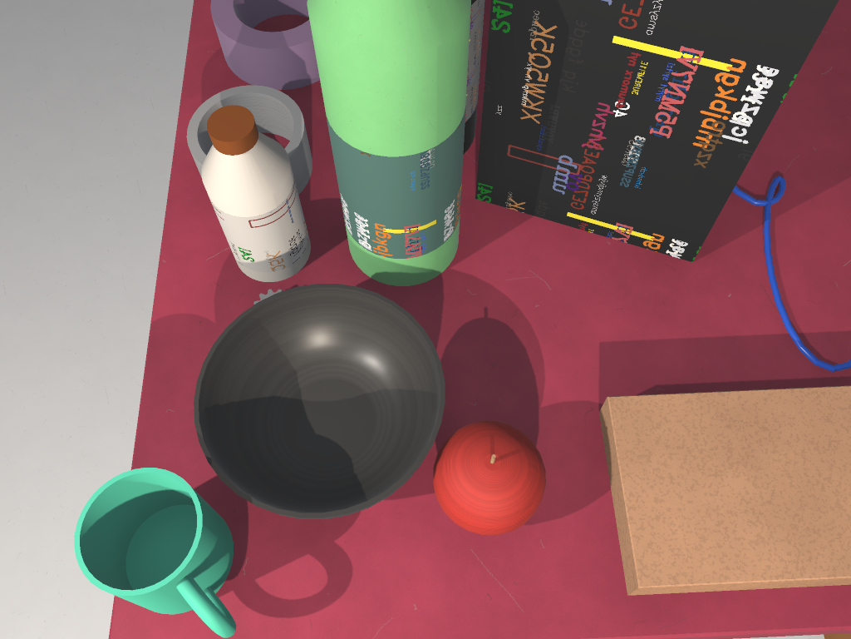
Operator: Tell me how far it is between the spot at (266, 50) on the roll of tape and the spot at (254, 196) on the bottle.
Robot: About 21 cm
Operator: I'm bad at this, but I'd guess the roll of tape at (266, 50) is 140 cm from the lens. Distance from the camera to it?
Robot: About 66 cm
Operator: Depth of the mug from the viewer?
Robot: About 51 cm
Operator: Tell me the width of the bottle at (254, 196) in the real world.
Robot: About 6 cm
